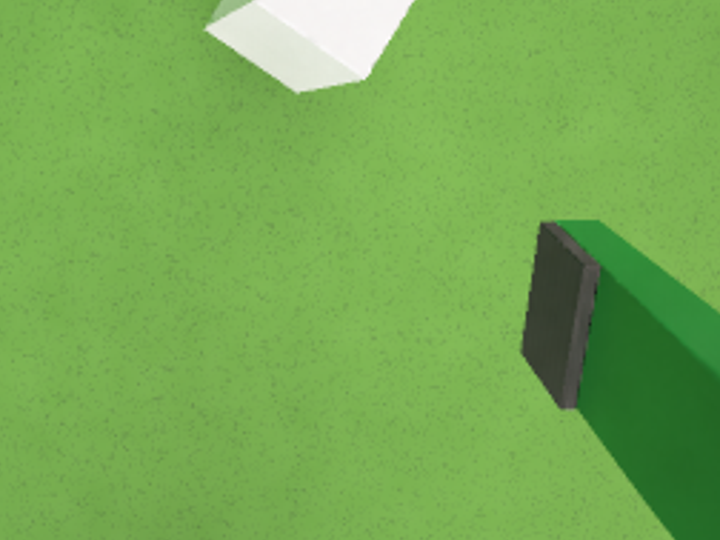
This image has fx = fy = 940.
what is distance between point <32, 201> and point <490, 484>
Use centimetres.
17 centimetres
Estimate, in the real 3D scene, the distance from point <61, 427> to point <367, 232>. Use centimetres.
10.8 centimetres
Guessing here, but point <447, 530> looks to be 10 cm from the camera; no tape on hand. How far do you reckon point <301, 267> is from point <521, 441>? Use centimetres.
9.4 centimetres
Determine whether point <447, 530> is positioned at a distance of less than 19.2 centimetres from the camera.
No
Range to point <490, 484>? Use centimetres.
31.9 centimetres
